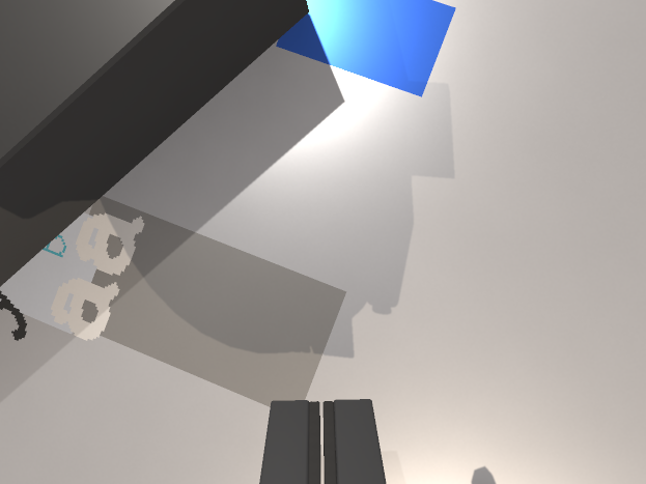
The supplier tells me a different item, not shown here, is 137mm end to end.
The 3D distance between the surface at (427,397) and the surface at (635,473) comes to 53mm.
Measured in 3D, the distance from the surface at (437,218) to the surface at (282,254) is 42mm.
